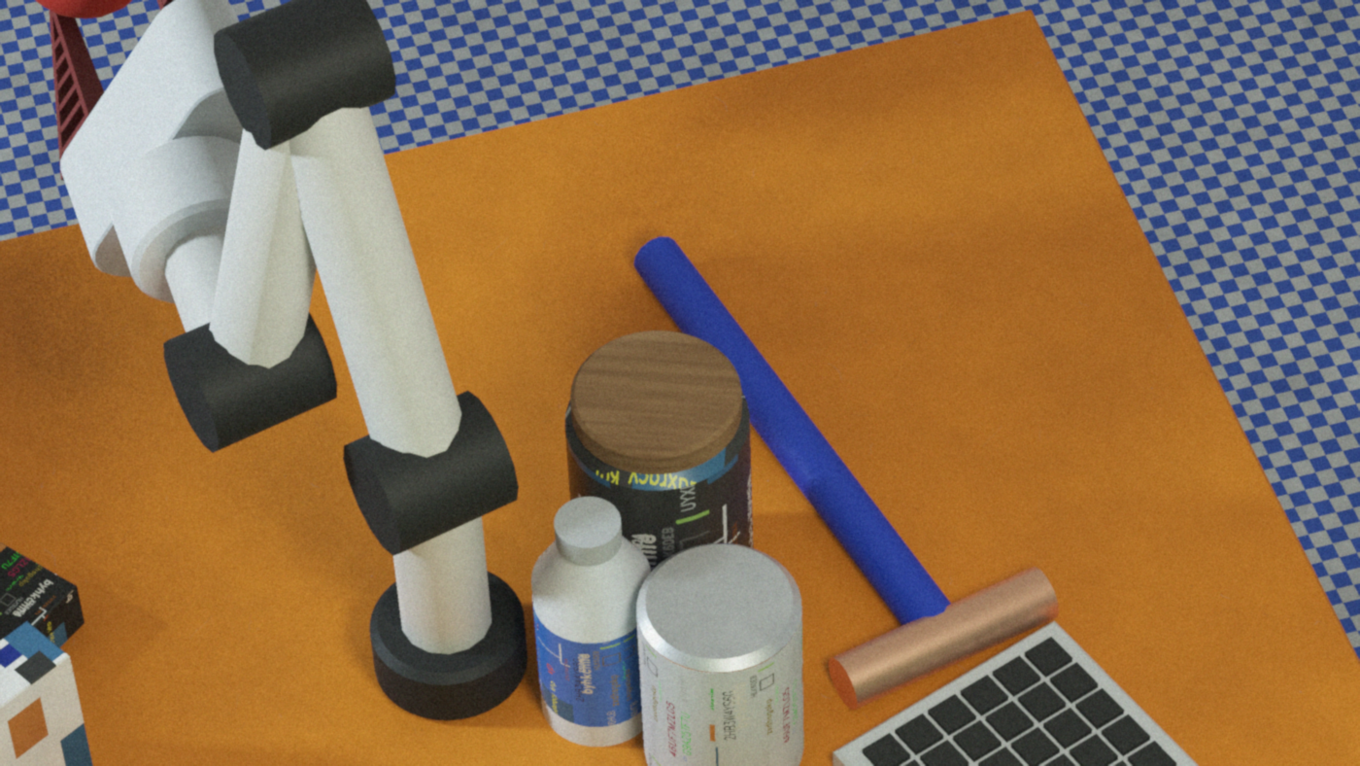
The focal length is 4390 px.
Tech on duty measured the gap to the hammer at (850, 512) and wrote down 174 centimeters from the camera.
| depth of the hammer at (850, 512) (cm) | 174 |
